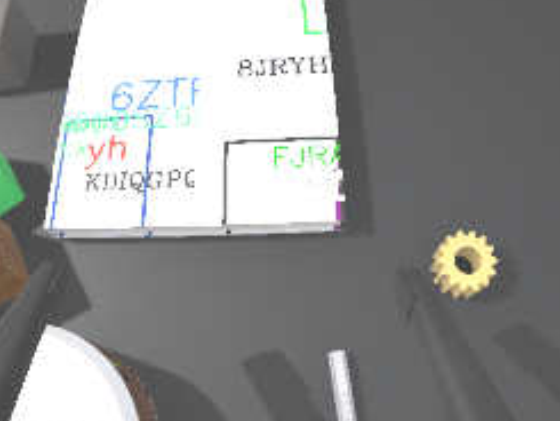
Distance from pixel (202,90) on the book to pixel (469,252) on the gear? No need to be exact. 0.13 metres
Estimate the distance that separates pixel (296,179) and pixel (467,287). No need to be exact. 0.08 metres
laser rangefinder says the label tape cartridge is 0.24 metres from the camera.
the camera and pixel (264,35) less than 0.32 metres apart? yes
